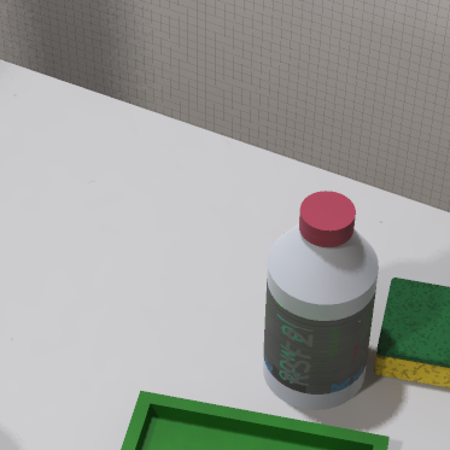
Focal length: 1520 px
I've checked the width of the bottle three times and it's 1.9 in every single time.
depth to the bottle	26.6 in
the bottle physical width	1.9 in
